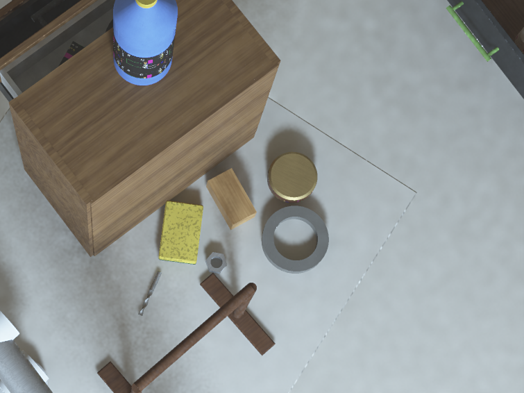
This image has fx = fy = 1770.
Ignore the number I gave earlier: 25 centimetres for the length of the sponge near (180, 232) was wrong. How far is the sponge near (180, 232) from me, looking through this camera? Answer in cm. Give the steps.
Real span ≈ 10.3 cm
Opposite edges: (177, 262), (184, 203)
Span in the image = √((184 − 177)² + (262 − 203)²) = 59 px
Distance = focal length × real span ÷ span in the image = 1770 × 10.3 ÷ 59 = 309.0 cm
